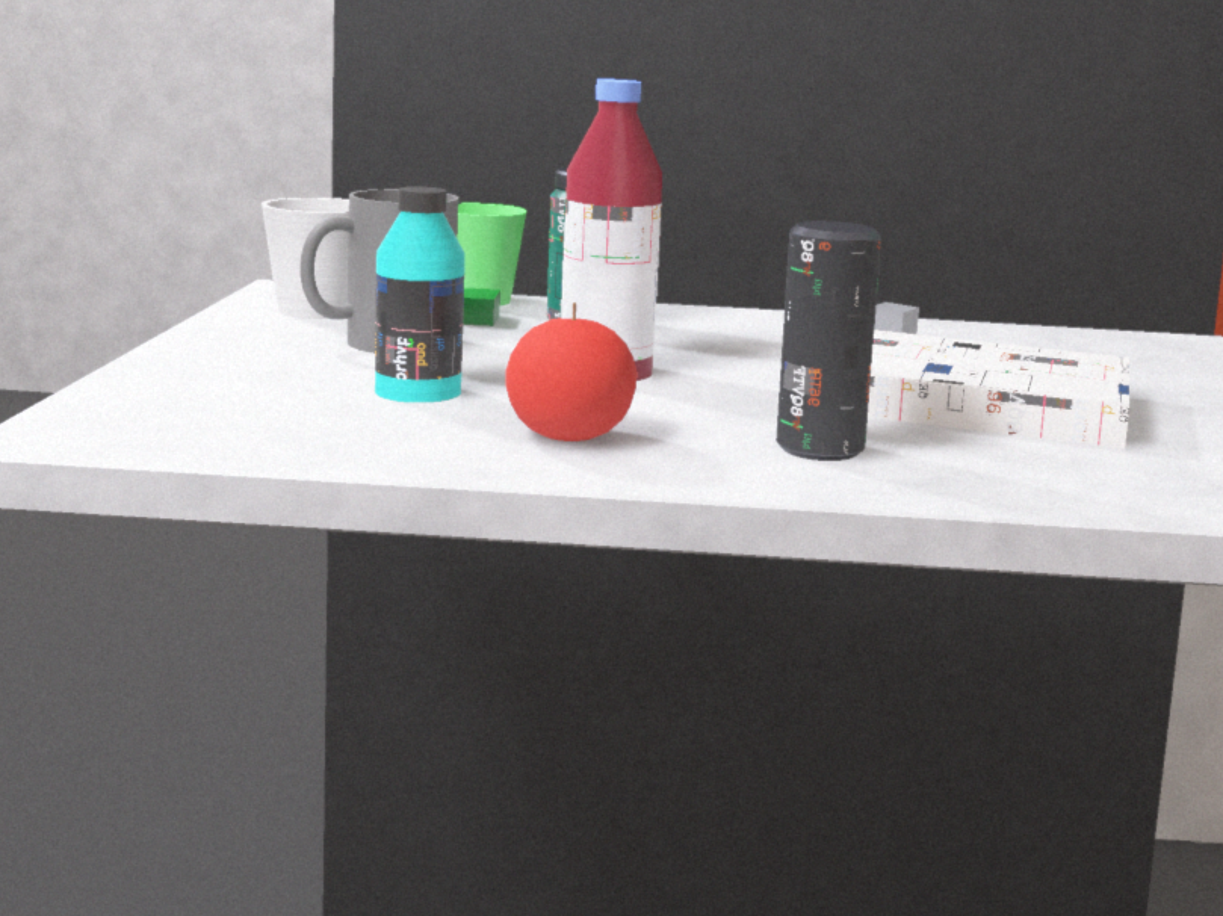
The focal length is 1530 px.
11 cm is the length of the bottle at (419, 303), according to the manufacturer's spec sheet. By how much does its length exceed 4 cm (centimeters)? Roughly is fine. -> 7 cm
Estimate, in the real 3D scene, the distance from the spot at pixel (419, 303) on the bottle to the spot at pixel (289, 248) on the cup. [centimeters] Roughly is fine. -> about 22 cm
